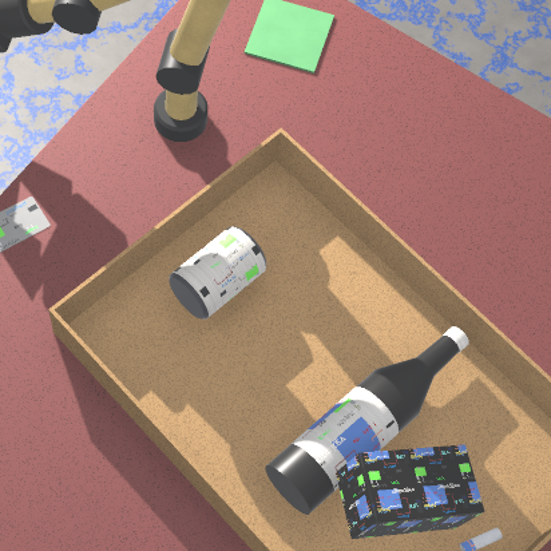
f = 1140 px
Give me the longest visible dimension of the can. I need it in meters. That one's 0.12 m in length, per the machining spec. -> It's 0.12 m long.
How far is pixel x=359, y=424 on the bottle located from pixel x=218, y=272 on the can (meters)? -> 0.25 m
